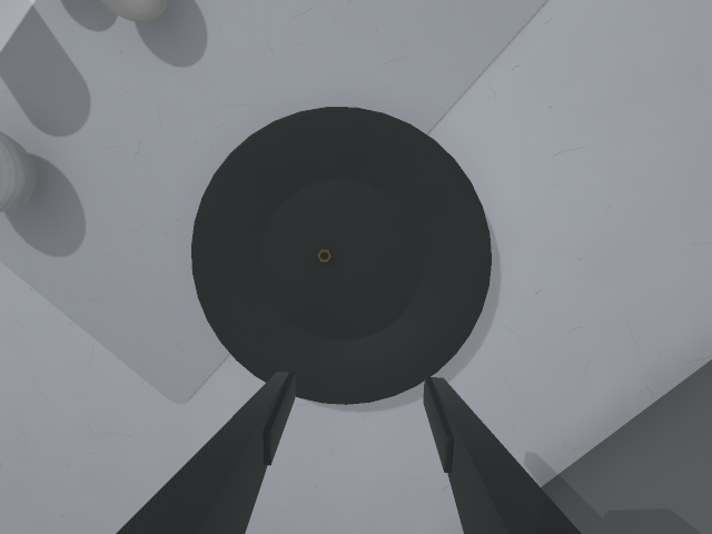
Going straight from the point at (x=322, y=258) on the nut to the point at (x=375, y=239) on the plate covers 4.6cm.
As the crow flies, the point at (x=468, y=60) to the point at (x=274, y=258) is 21.3cm.
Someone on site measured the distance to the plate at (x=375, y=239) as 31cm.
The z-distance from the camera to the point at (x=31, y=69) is 30.5cm.
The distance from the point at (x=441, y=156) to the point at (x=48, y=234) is 36.8cm.
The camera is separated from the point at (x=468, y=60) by 28.5cm.
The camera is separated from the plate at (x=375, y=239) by 31cm.
